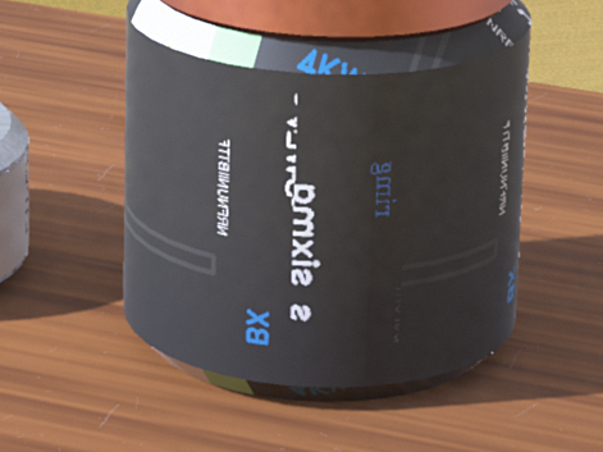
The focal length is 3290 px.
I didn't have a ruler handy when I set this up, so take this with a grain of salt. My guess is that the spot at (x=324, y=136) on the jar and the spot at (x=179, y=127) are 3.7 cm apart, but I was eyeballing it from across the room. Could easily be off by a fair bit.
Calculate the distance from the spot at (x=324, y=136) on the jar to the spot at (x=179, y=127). About 3.3 cm
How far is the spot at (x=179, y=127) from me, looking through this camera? About 68.9 cm
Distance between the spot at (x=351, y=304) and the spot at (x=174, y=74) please About 6.1 cm
